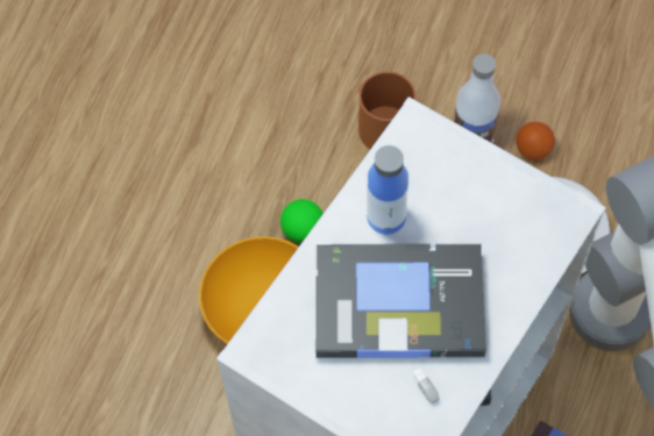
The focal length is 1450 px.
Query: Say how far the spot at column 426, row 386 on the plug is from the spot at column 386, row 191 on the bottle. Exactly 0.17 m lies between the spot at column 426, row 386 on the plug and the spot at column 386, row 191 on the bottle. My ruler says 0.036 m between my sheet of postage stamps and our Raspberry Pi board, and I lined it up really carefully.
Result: Straight line: 0.17 m.
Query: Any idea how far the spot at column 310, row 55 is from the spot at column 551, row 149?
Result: 0.33 m
